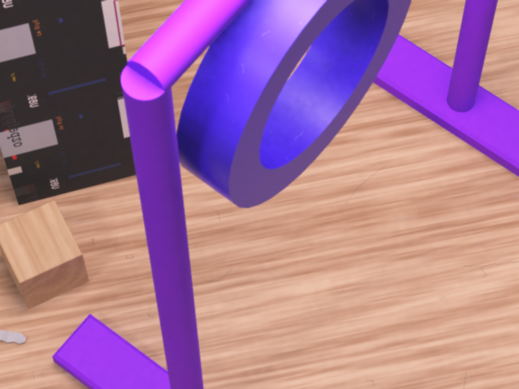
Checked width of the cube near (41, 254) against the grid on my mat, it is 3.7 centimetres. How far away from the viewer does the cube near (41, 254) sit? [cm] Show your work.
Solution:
Physical size = 3.7 cm (given)
Endpoints: (8, 269), (74, 239)
Size in the image = sqrt((74 - 8)**2 + (269 - 239)**2) = 72 px
Focal length ~ 1650 px
Depth = focal length * physical size / size in the image = 1650 * 3.7 / 72 = 84.8 cm
